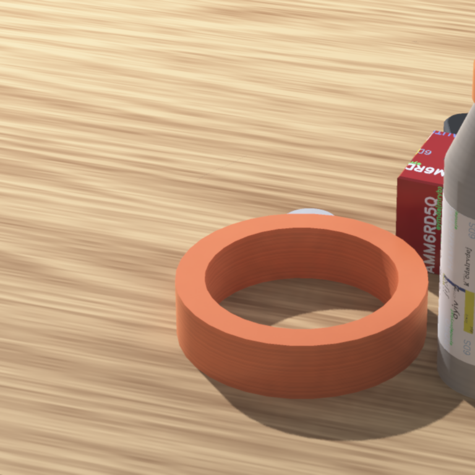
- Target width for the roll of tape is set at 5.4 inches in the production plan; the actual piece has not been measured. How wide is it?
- 3.8 inches
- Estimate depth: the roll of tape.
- 33.8 inches
